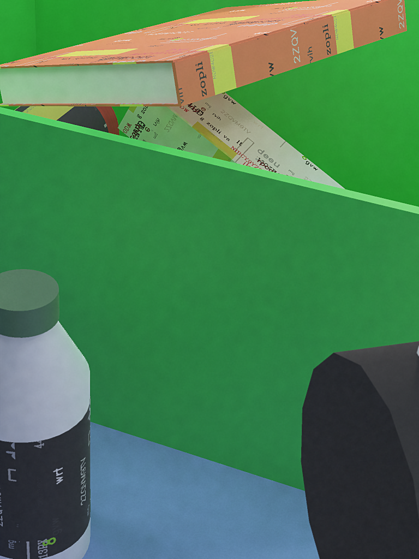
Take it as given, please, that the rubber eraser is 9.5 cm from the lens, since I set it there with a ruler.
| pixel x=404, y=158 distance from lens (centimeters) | 76.8 |
